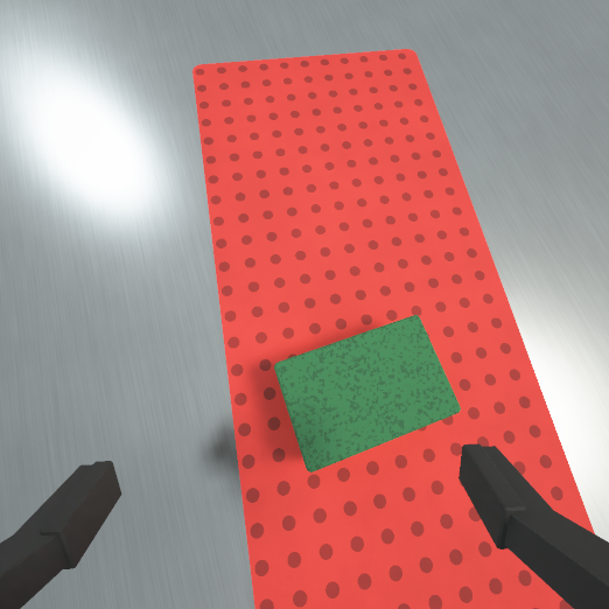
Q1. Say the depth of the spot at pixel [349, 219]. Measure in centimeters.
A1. about 25.1 centimetres

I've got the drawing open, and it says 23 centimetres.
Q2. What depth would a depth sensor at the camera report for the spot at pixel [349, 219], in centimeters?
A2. 23 centimetres

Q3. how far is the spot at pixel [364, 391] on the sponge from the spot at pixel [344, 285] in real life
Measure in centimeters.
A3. about 7.7 centimetres

